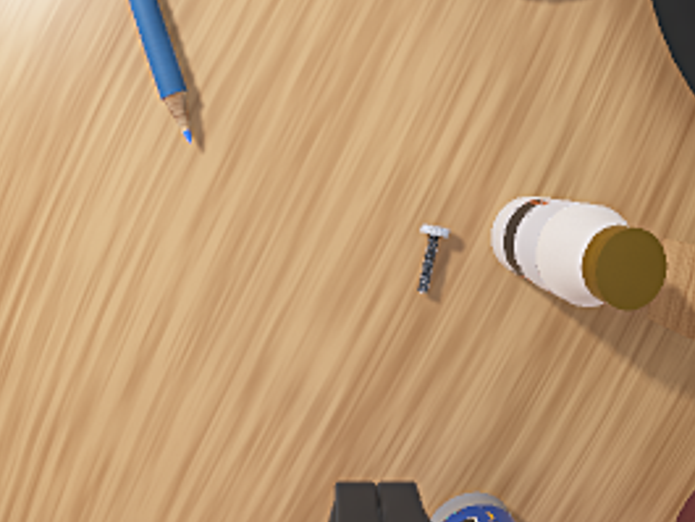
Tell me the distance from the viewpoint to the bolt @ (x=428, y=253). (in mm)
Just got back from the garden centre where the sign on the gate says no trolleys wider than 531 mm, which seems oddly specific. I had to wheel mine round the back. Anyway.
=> 322 mm
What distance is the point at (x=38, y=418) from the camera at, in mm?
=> 334 mm
